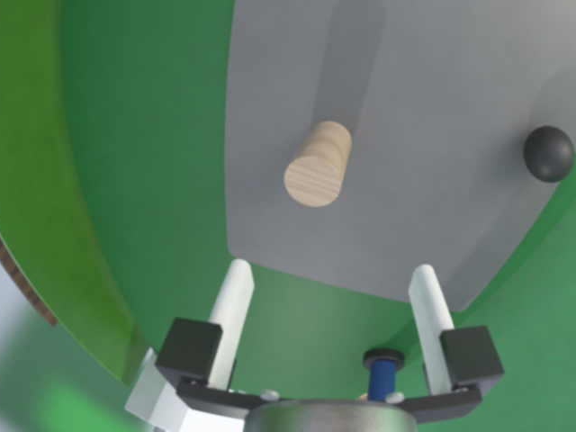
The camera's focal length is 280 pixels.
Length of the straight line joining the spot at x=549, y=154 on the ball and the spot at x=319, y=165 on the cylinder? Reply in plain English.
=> Looks like 8.1 in.
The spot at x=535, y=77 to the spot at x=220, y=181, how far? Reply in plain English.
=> It's about 14.9 in.
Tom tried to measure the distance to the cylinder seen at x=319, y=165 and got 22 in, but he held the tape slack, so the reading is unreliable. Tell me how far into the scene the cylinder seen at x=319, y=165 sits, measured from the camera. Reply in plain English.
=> The depth is 8 in.
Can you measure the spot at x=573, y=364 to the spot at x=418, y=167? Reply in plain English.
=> Looks like 17.8 in.
